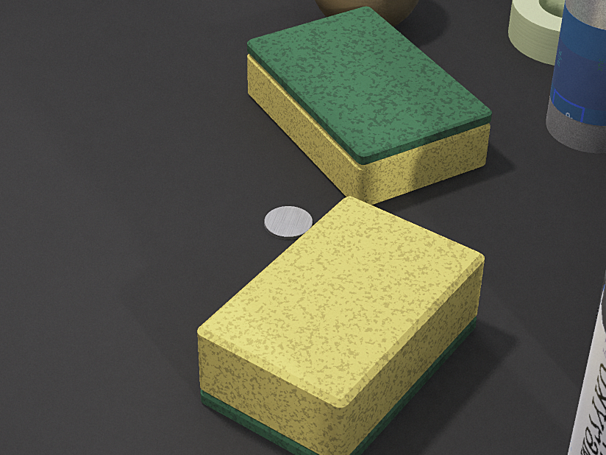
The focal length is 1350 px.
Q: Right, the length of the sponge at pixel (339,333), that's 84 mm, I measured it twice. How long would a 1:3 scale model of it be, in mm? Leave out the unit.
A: 28
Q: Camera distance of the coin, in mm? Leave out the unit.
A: 473
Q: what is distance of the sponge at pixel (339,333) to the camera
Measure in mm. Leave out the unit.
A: 388
